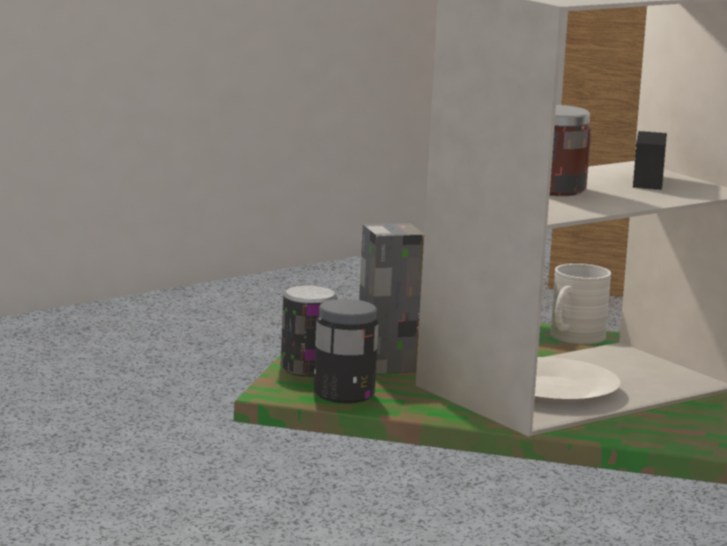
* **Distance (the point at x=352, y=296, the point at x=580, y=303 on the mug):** 8.5 ft
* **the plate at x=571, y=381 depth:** 9.4 ft
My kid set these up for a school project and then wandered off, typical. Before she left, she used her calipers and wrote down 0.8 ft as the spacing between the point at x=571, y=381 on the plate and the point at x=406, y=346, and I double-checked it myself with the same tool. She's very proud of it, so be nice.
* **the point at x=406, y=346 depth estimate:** 10.1 ft
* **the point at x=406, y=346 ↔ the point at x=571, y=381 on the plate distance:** 0.8 ft
